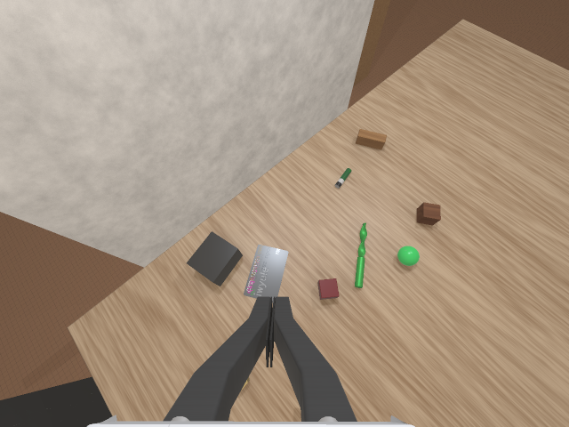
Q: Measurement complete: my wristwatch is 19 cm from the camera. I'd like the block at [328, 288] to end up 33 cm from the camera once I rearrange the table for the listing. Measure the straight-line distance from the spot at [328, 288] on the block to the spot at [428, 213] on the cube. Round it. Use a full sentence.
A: Taking depth into account, the spot at [328, 288] on the block and the spot at [428, 213] on the cube are 21 cm apart.
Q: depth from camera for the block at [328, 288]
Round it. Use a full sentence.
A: The block at [328, 288] sits 38 cm from the camera.
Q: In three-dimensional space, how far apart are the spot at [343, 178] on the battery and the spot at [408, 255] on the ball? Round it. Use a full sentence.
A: Taking depth into account, the spot at [343, 178] on the battery and the spot at [408, 255] on the ball are 17 cm apart.
